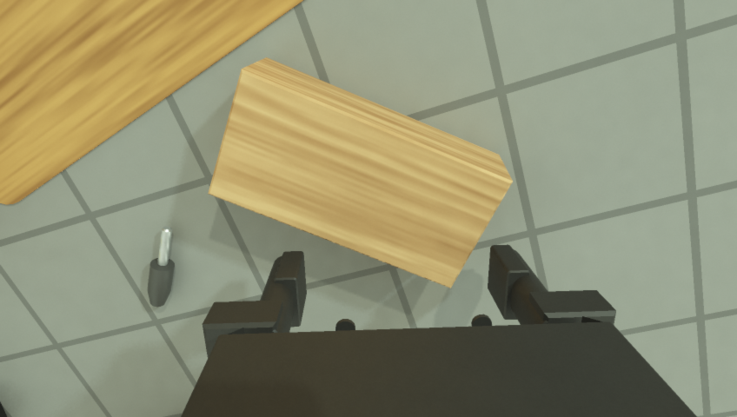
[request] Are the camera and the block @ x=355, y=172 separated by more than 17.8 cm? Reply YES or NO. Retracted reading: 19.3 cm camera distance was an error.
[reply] NO
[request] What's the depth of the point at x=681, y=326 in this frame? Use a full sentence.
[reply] The camera is separated from the point at x=681, y=326 by 19.4 cm.
